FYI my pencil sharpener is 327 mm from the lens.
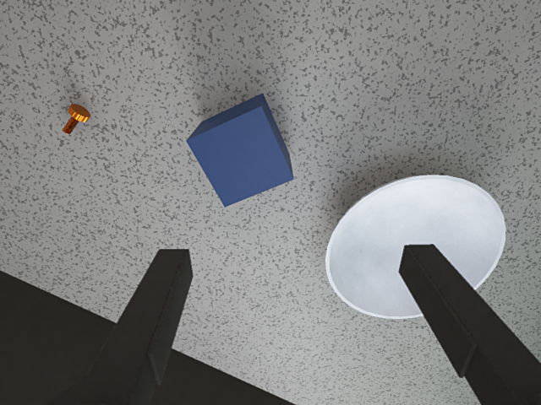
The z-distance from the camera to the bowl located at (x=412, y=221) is 287 mm.
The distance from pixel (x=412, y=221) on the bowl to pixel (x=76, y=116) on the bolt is 288 mm.
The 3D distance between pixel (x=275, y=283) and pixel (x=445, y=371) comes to 255 mm.
